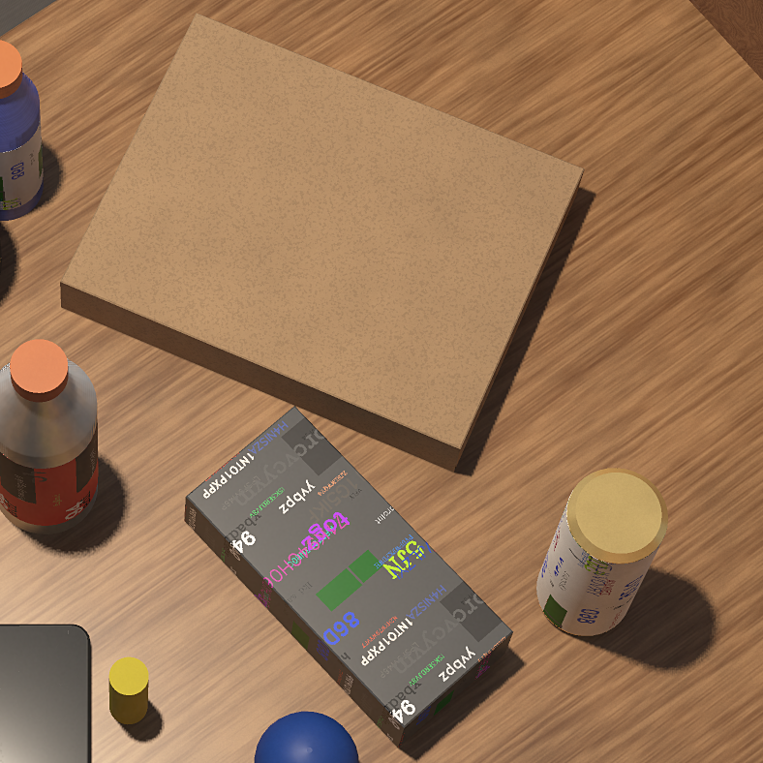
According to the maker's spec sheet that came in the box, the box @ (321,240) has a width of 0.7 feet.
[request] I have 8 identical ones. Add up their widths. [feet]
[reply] 5.6 feet
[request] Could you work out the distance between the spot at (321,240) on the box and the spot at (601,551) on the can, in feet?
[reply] 0.8 feet
